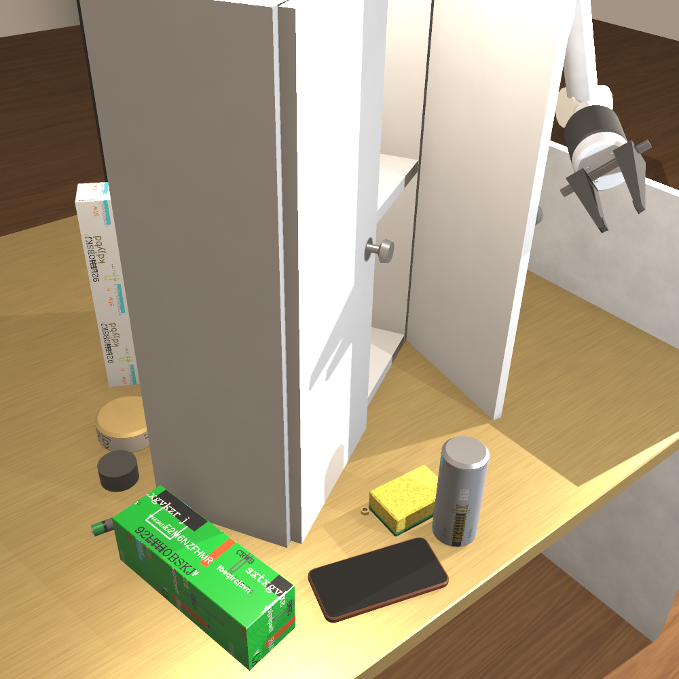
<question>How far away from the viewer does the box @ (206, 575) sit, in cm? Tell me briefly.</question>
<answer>The camera sees the box @ (206, 575) at a depth of 83.1 centimetres.</answer>
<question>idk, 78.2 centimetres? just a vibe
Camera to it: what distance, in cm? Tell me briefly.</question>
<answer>Measured from the camera, the box @ (206, 575) is 83.1 centimetres away.</answer>
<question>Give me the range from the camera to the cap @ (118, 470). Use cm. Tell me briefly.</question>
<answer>Along the camera's viewing axis, the cap @ (118, 470) is 101.3 centimetres out.</answer>
